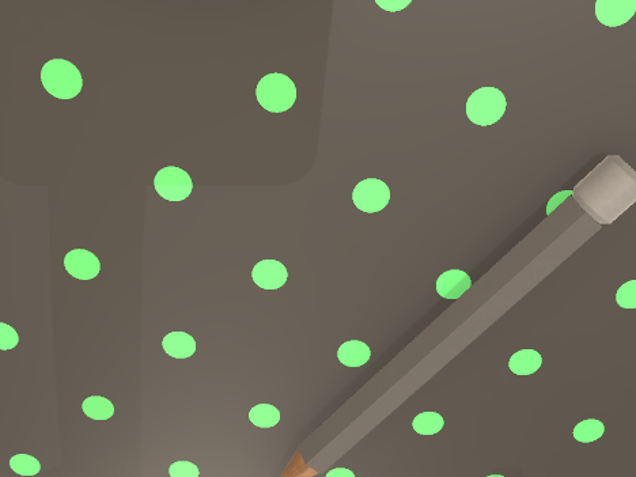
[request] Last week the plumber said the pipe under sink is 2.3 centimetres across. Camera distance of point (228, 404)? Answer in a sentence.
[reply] The z-distance from the camera to point (228, 404) is 13.1 centimetres.
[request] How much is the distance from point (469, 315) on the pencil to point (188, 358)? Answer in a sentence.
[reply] A string stretched from point (469, 315) on the pencil to point (188, 358) would measure 5.1 centimetres.
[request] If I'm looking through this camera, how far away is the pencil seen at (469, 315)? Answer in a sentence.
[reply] The pencil seen at (469, 315) has a depth from the camera of 11.3 centimetres.
